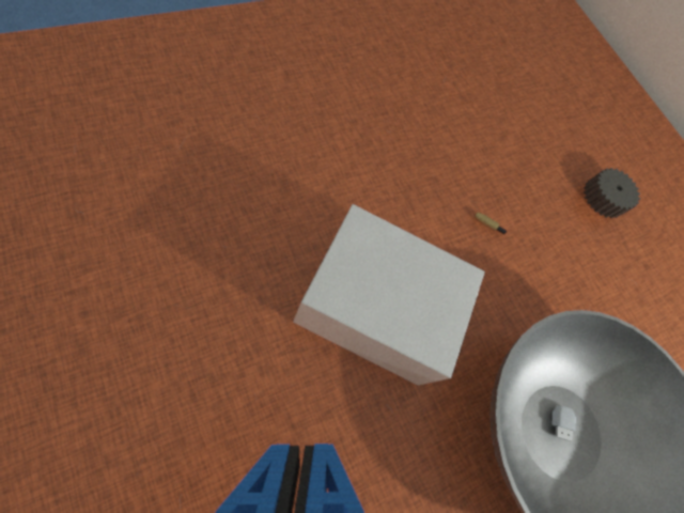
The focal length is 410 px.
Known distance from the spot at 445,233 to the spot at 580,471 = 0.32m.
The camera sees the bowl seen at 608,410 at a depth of 0.5m.
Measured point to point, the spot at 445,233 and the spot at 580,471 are 0.32m apart.
